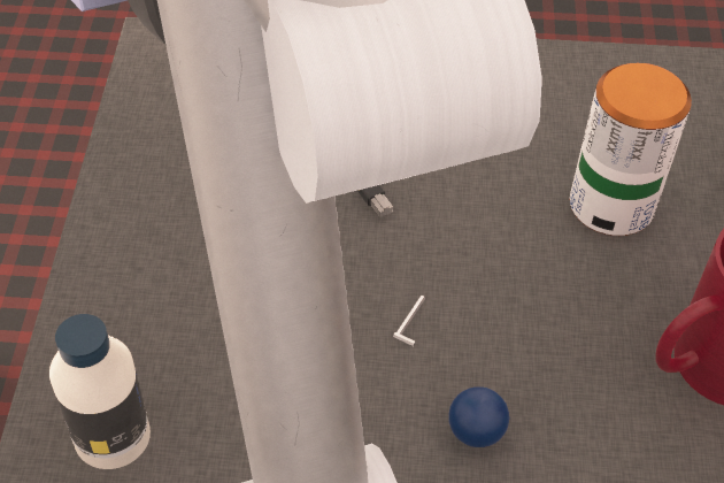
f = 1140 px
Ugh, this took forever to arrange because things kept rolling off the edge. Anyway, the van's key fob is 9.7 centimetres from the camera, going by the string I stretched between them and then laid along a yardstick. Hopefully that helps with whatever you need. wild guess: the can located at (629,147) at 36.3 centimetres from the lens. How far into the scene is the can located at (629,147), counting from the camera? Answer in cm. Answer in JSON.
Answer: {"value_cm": 79.8}
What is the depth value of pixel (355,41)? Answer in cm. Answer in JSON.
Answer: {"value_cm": 32.7}
